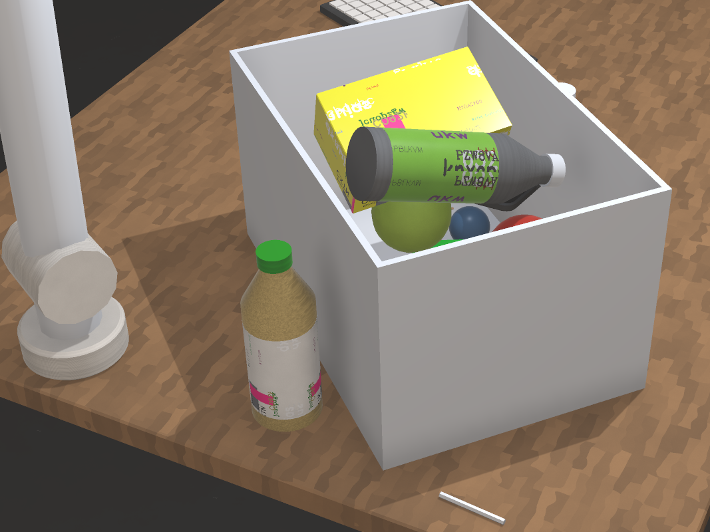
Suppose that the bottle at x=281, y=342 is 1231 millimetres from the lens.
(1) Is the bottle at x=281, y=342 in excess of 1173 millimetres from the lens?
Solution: yep
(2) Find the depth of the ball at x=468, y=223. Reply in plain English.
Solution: The depth of the ball at x=468, y=223 is 1496 millimetres.
